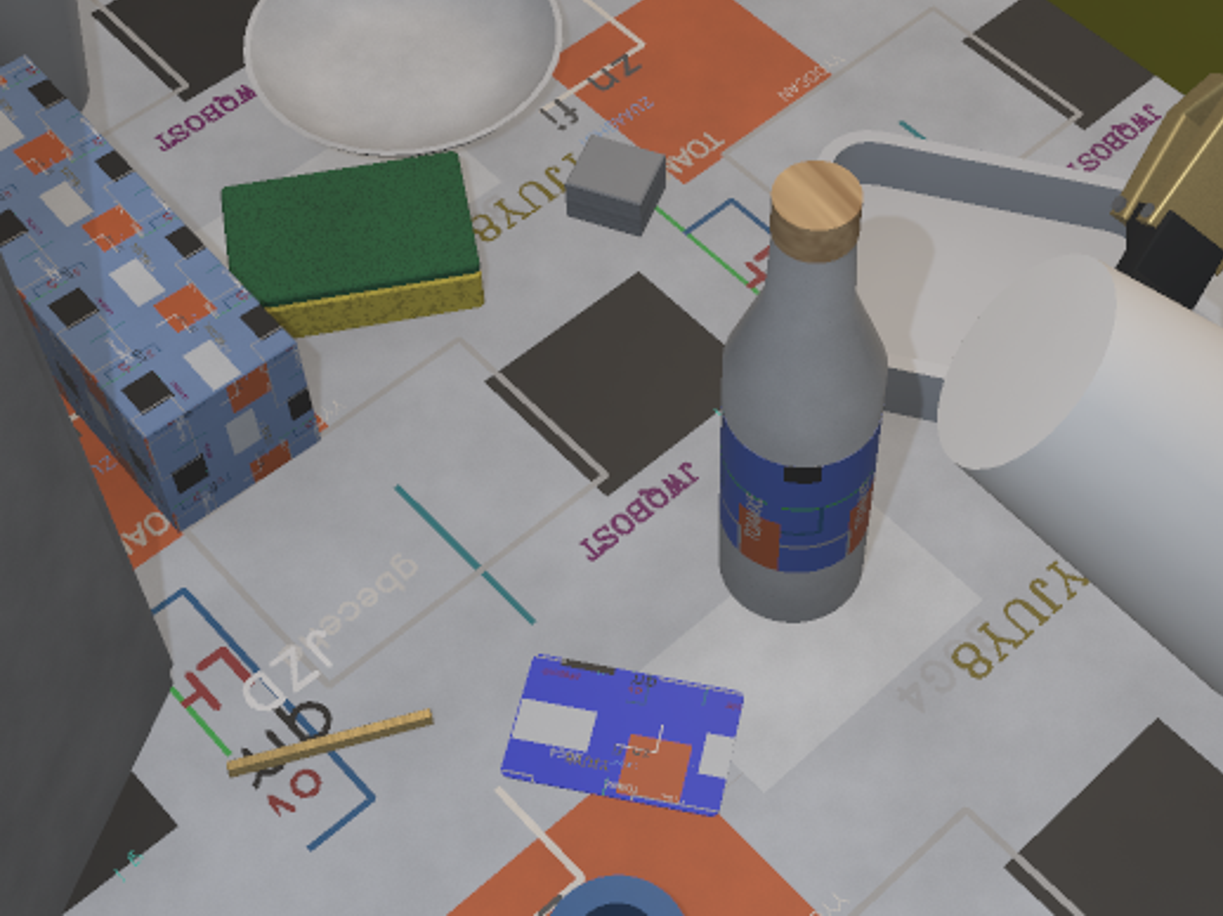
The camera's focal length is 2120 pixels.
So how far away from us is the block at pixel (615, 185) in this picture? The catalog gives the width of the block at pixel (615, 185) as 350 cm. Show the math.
350 cm can't be right, so I'll go by the picture.
Physical size ≈ 4.1 cm
Endpoints: (573, 173), (659, 197)
Apparent size = √((659 − 573)² + (197 − 173)²) = 89 px
Depth = focal length × physical size / apparent size = 2120 × 4.1 / 89 = 97.7 cm
